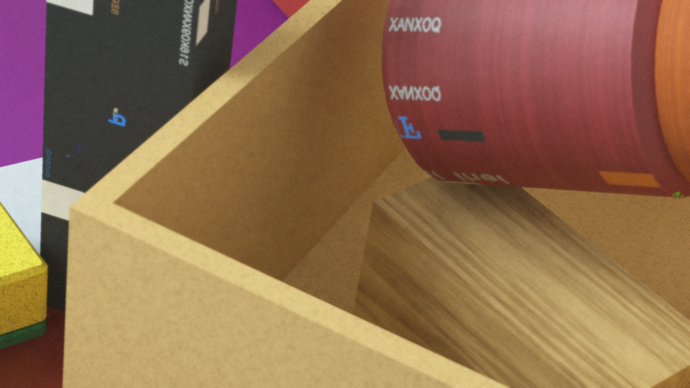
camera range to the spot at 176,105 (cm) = 53.4
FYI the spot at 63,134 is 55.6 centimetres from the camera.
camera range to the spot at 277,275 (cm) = 62.2
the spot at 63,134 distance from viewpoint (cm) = 55.6
